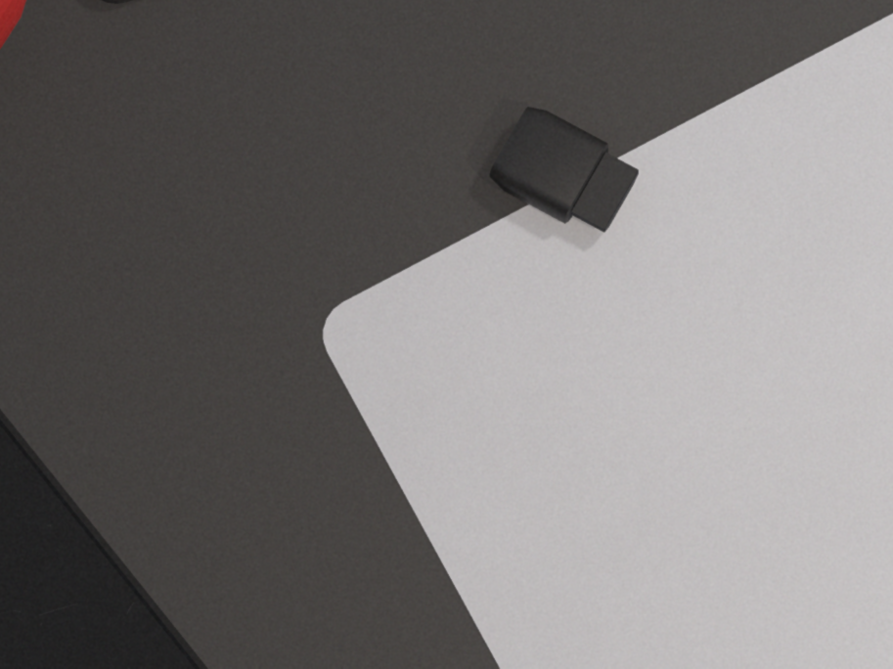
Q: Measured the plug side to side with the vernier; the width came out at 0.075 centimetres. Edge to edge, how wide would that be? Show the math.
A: 0.075 centimetres can't be right, so I'll go by the picture.
Distance ≈ 164.0 cm
Opposite edges: (543, 212), (586, 132)
Span in pixels = √((586 - 543)² + (212 - 132)²) = 91 px
Focal length ≈ 5000 px
Real span = distance · span in pixels / focal length = 164.0 · 91 / 5000 = 3.0 cm
